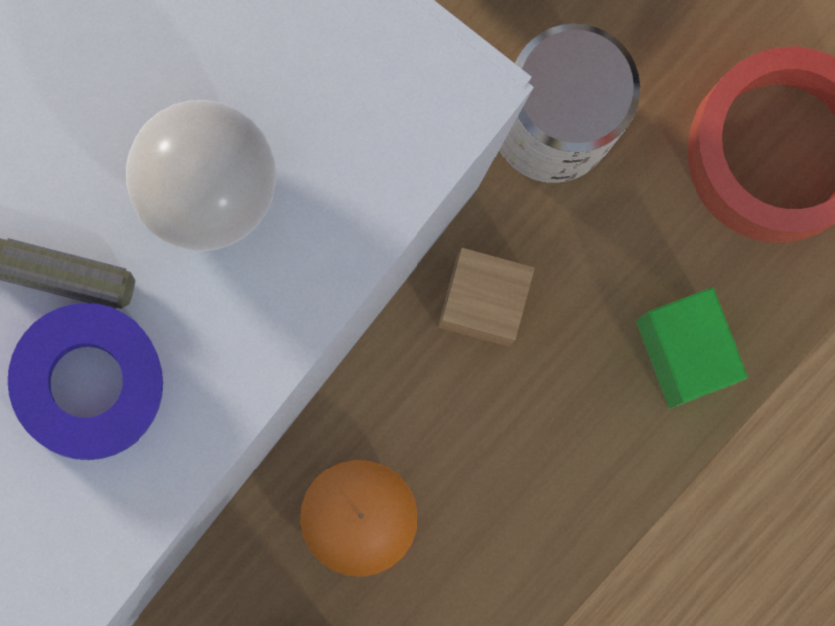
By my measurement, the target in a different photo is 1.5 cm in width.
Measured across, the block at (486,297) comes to 4 cm.
